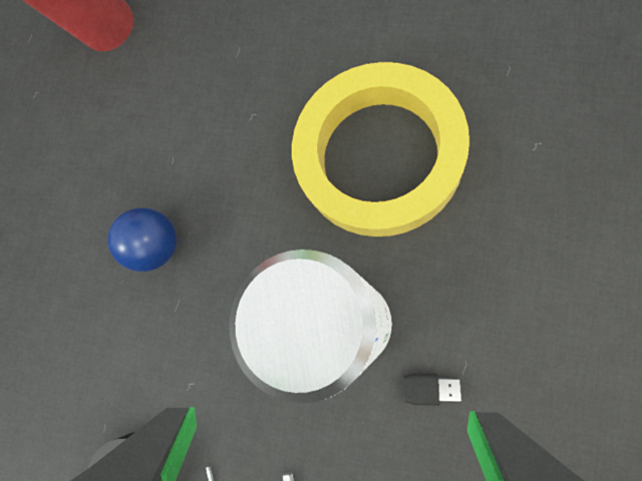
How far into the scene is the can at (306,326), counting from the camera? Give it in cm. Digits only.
15
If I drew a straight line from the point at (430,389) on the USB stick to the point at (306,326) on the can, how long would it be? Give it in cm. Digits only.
13.8
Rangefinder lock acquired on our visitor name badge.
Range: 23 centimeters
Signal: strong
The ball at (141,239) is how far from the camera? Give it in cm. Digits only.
27.6
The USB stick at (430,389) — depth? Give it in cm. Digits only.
25.5
